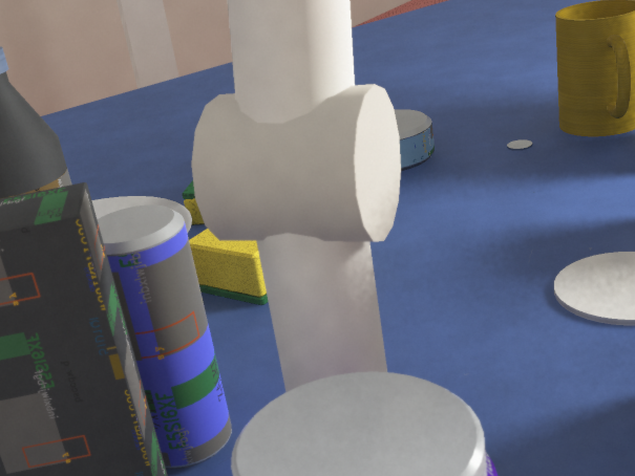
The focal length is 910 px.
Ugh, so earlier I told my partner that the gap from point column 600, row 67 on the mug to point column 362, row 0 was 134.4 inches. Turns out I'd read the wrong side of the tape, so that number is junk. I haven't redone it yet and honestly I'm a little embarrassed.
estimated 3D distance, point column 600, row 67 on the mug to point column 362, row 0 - 178.8 inches.
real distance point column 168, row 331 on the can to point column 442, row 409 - 7.4 inches.
